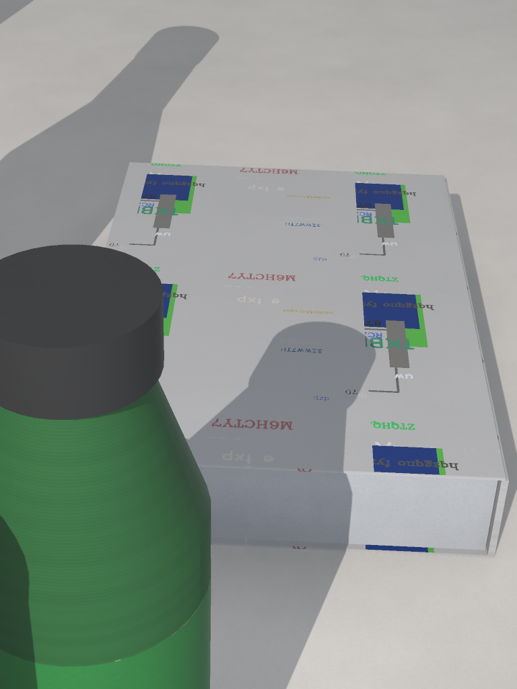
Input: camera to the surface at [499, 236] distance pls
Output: Approx. 50.3 cm
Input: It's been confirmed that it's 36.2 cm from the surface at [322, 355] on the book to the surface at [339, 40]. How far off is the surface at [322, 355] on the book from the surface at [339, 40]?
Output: 36.2 cm
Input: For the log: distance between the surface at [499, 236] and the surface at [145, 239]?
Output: Approx. 15.8 cm
